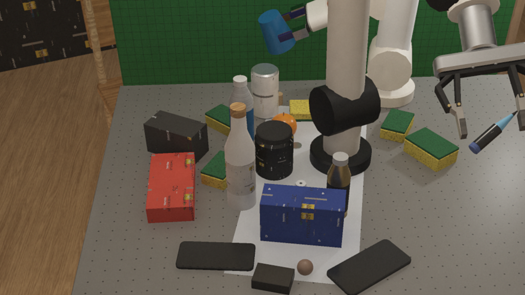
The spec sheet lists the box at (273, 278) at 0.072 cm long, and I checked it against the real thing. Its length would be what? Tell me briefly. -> That 0.072 cm doesn't fit this picture. I'd estimate 0.072 metres.
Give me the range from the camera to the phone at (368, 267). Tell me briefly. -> Looks like 1.203 metres.
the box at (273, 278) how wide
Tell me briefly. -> Around 0.049 metres across.
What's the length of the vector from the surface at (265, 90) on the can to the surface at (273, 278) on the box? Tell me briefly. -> Somewhere around 0.554 metres.
